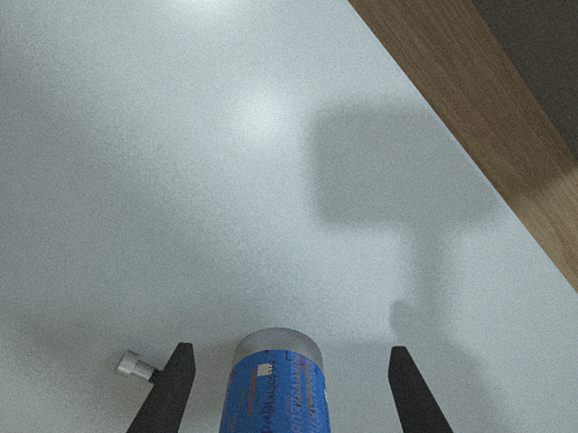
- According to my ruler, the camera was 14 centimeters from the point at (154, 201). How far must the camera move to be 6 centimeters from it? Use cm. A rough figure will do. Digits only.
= 8
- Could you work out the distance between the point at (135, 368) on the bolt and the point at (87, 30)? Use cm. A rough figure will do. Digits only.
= 14
